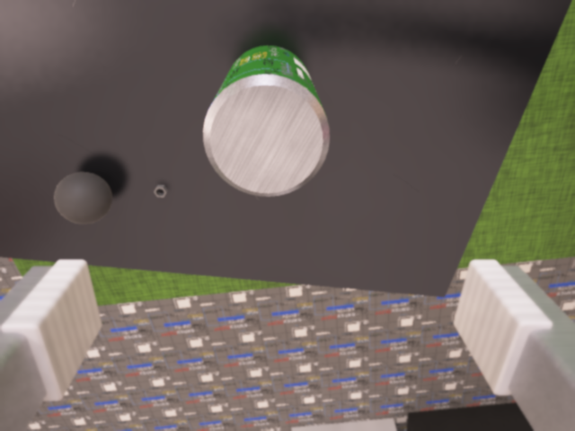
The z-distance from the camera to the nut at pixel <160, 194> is 35.1 centimetres.
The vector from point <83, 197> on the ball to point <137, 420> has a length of 180.9 centimetres.
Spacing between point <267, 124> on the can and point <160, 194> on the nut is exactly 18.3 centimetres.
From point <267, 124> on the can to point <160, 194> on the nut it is 18.3 centimetres.
